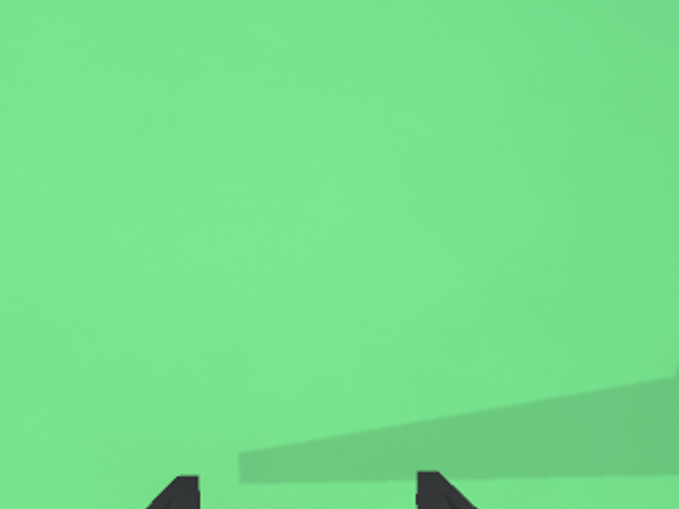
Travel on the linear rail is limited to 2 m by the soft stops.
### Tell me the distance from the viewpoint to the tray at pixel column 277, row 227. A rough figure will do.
0.1 m

